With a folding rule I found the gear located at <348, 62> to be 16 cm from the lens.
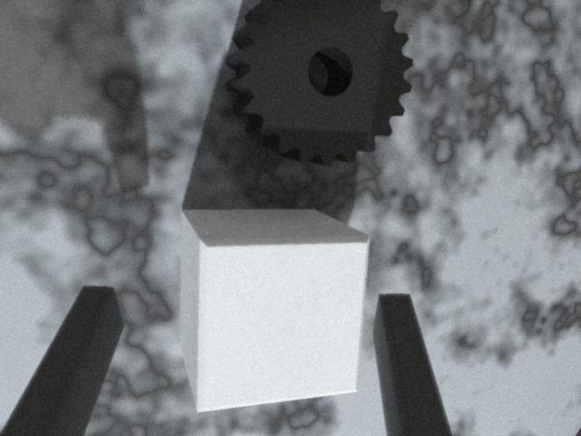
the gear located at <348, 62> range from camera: 16 cm
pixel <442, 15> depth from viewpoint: 19 cm
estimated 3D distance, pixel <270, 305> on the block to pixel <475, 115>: 12 cm
